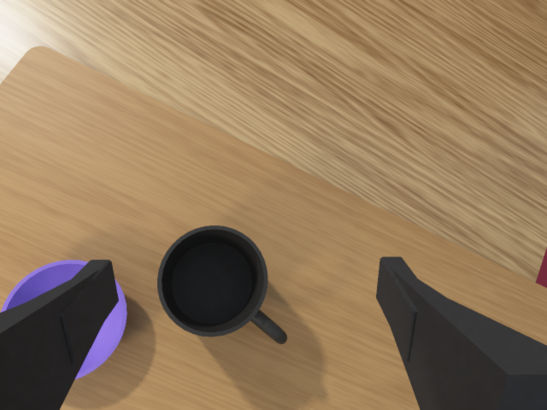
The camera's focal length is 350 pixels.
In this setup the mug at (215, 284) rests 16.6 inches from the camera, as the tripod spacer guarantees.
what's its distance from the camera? 16.6 inches
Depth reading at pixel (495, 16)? 24.8 inches
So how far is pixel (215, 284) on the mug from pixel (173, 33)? 14.2 inches
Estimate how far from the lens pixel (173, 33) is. 19.8 inches
